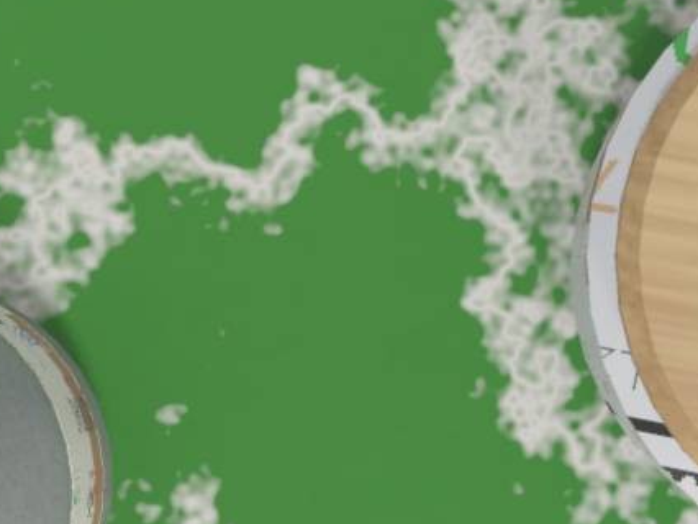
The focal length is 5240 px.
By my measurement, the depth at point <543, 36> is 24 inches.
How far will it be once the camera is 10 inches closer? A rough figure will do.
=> 14 inches.
